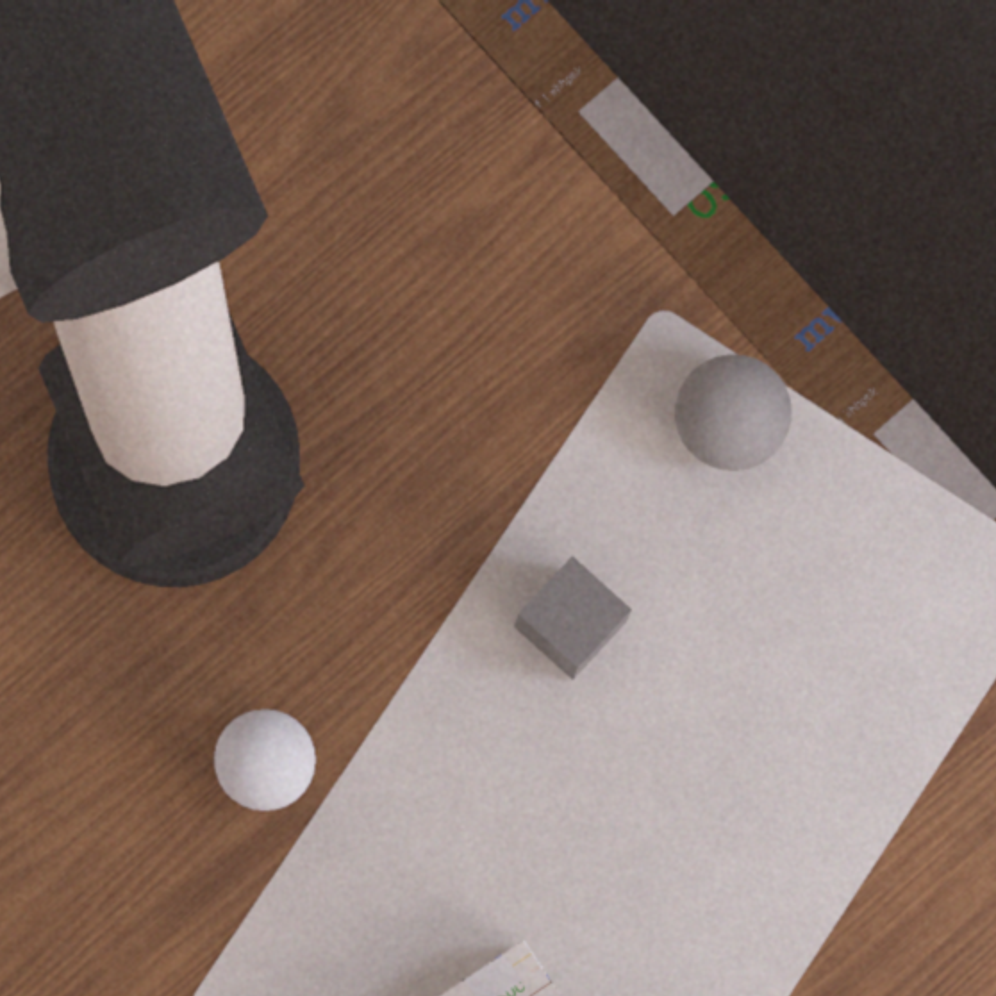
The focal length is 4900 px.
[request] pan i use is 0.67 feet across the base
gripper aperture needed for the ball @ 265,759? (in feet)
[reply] about 0.2 feet
